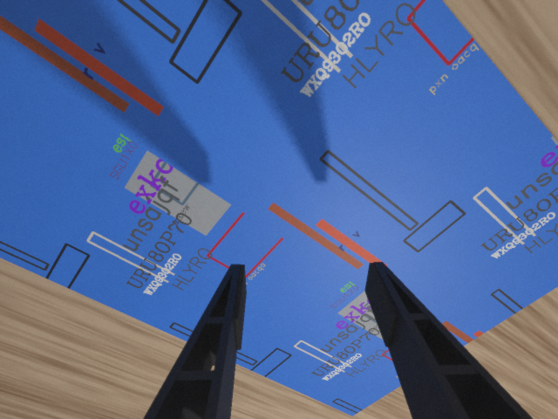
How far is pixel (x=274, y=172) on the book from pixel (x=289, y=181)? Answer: 0.6 centimetres.
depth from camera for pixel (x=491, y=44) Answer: 11.3 centimetres.
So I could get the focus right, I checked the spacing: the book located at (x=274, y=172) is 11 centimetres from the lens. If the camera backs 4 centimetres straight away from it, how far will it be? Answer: 15 centimetres.
